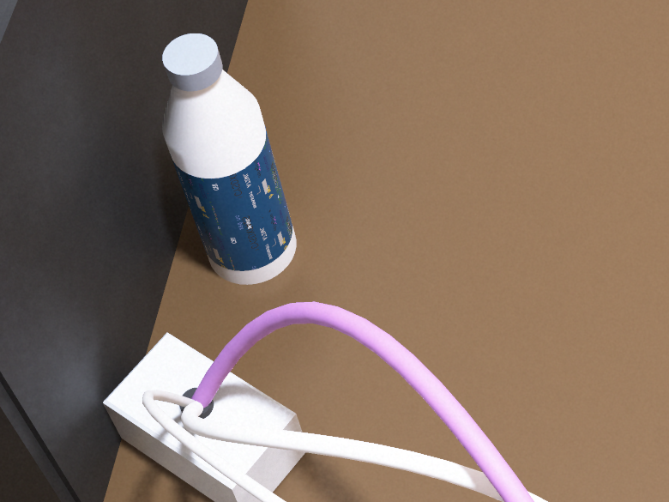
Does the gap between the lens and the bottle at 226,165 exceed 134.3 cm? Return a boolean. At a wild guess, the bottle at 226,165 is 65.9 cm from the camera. false
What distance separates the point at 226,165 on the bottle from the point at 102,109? approximately 7.4 cm
